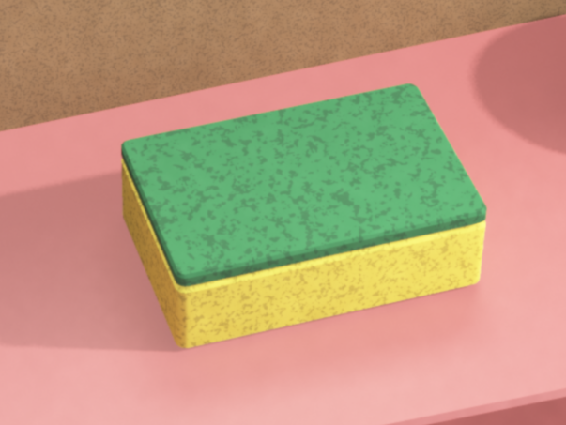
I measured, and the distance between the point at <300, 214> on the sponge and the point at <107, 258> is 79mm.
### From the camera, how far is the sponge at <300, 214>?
848mm.

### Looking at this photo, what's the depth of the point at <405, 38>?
971mm.

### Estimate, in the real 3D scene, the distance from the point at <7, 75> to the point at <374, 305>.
166mm.

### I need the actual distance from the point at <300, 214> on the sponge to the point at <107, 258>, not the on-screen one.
79mm.

